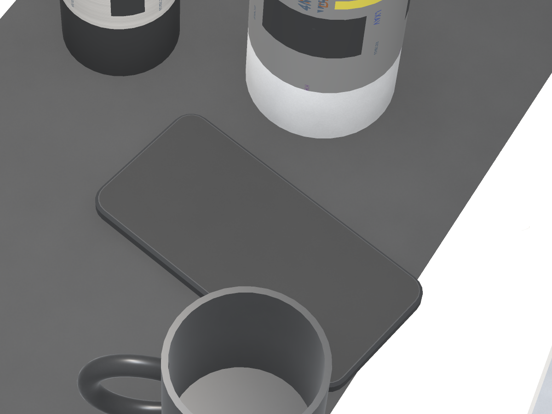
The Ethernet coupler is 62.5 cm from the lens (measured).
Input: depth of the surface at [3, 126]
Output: roughly 95.5 cm
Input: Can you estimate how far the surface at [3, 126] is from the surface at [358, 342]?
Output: roughly 21 cm
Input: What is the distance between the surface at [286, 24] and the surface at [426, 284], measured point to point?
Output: roughly 14.2 cm
